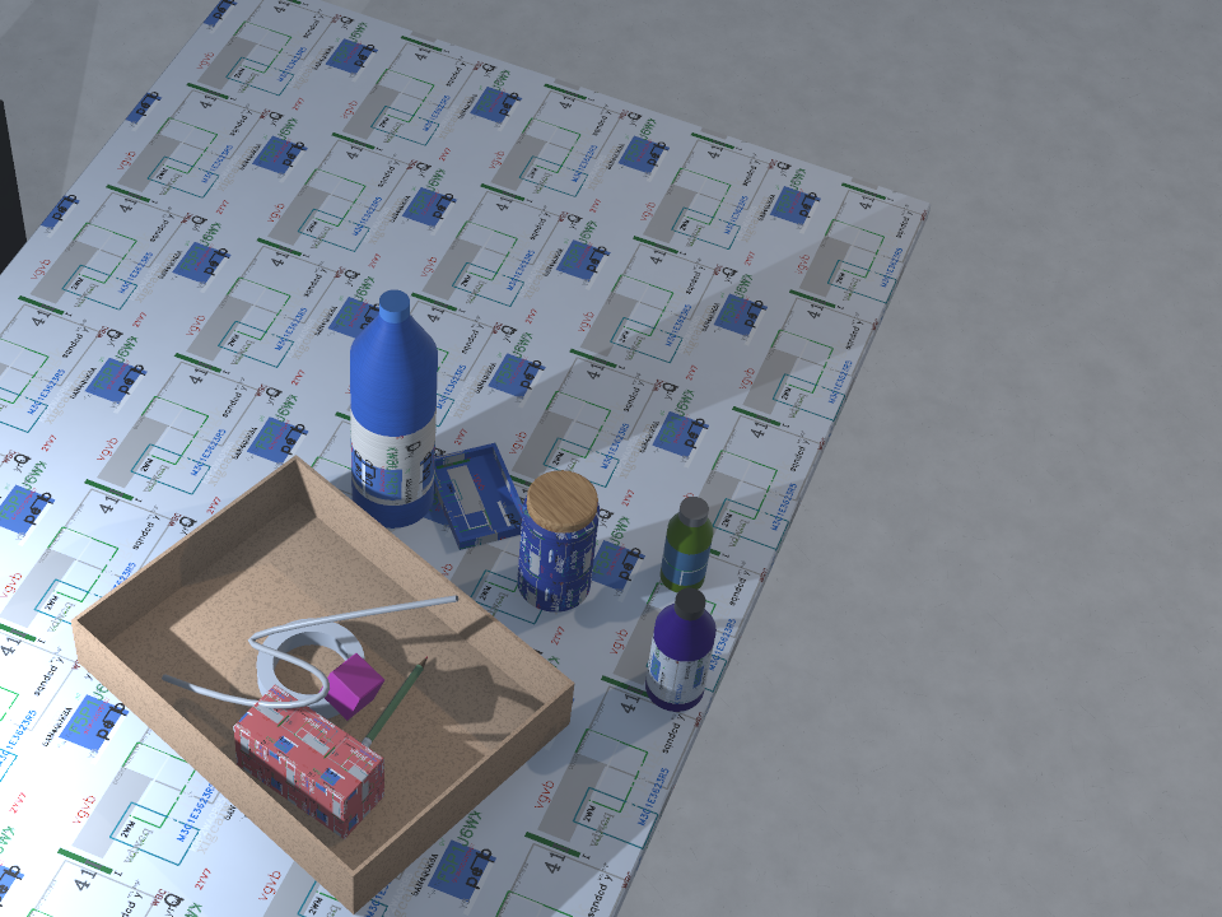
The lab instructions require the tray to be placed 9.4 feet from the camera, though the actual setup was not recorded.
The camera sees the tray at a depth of 8.2 feet.
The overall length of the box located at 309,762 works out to 0.5 feet.
